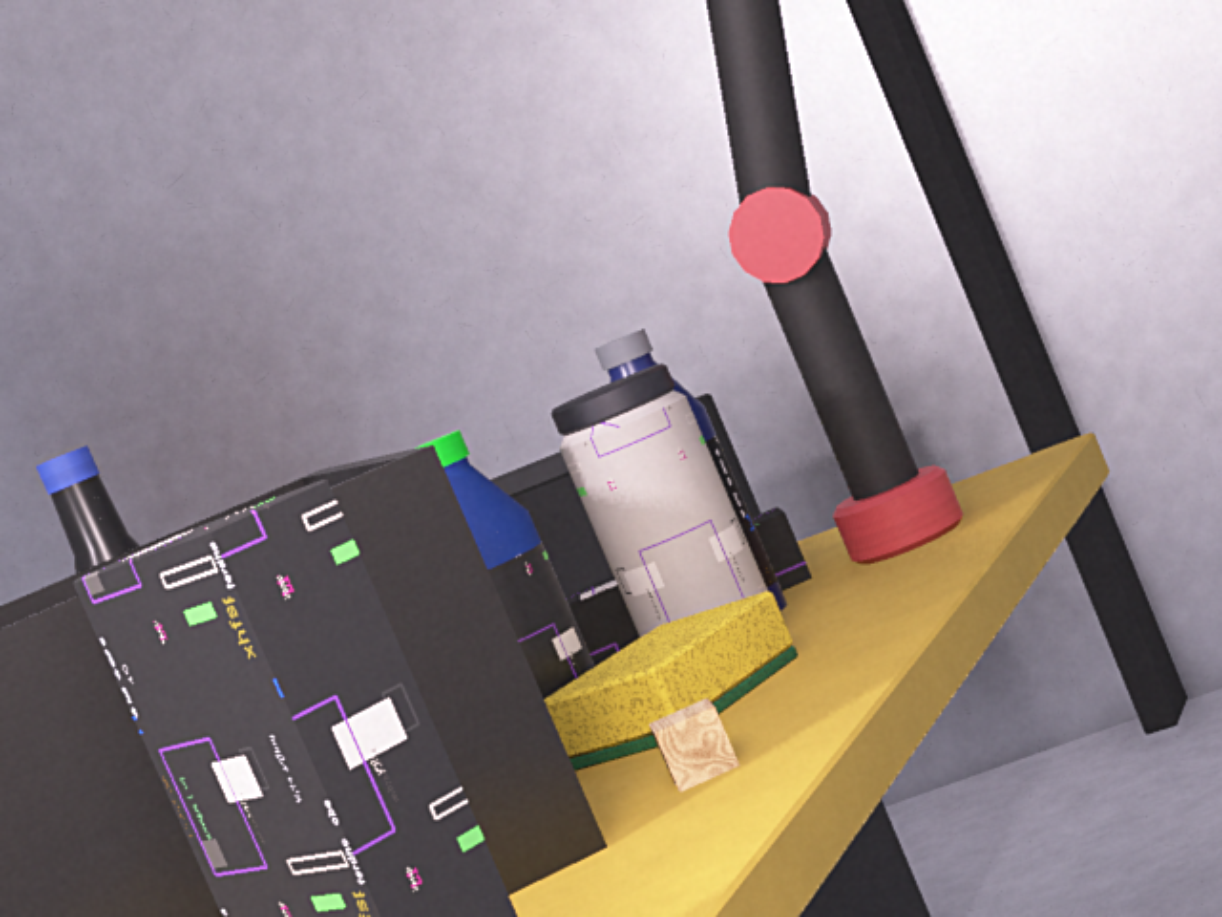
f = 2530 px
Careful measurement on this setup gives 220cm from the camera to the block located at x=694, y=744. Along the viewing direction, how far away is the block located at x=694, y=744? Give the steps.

Distance from the camera ~ 220.0 cm (given)
No estimate is needed, so the answer is 220.0 cm.
